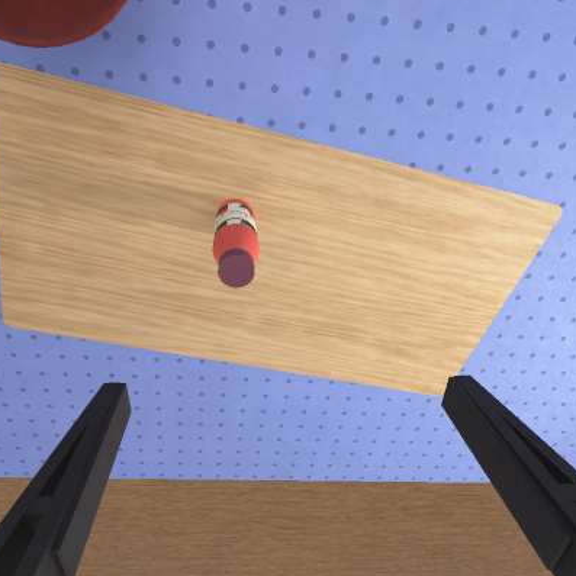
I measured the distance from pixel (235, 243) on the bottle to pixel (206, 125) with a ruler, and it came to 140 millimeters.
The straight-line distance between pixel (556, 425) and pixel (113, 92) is 801 millimeters.
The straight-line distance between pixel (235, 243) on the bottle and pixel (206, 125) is 140 millimeters.
